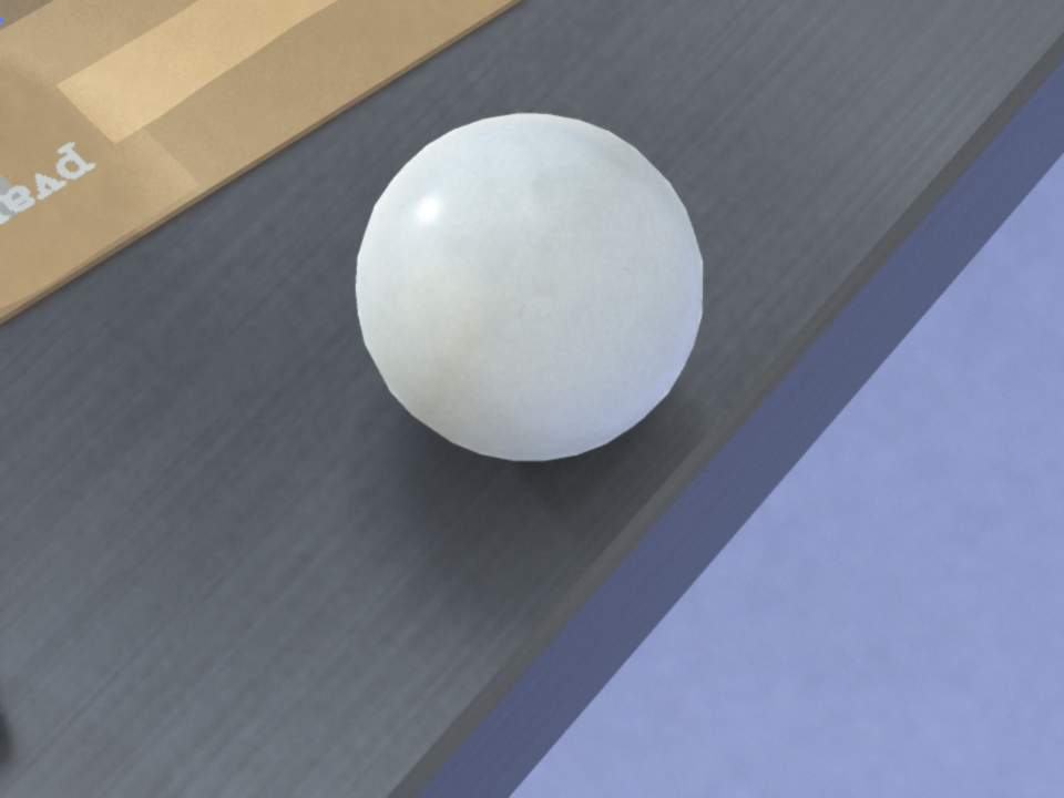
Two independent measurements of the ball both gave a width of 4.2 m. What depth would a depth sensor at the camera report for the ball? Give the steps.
4.2 m can't be right, so I'll go by the picture.
Actual size: about 4.2 cm
Edges: (356, 287), (702, 287)
Apparent size = 702 - 356 = 346 px
Focal length: about 3590 px
Depth = focal length * actual size / apparent size = 3590 * 4.2 / 346 = 43.6 cm
